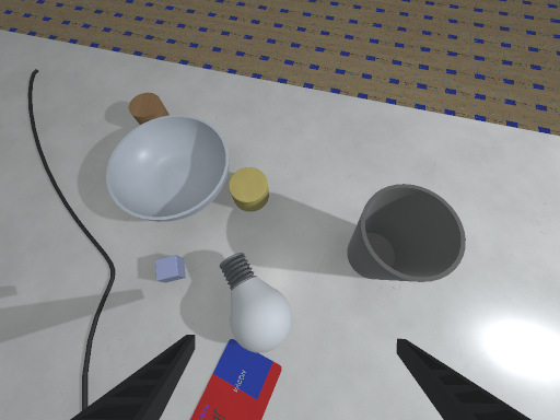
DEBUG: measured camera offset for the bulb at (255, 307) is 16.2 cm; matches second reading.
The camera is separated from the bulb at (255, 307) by 16.2 cm.
